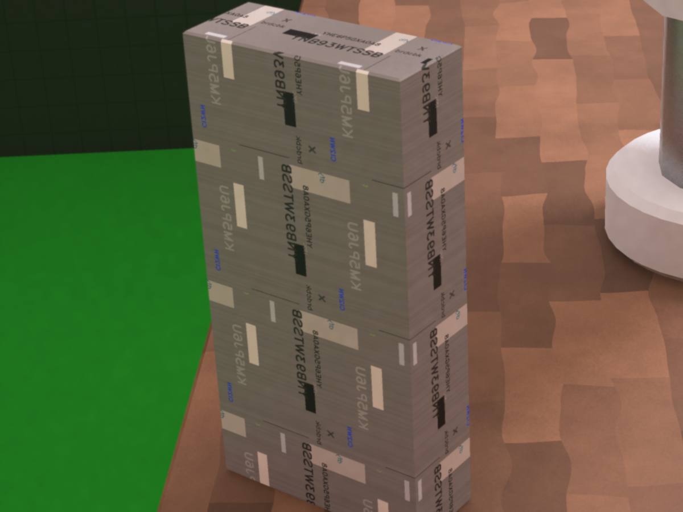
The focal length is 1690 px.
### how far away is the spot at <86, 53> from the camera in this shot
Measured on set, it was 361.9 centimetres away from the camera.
361.9 centimetres

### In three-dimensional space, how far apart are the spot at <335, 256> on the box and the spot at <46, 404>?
223.1 centimetres

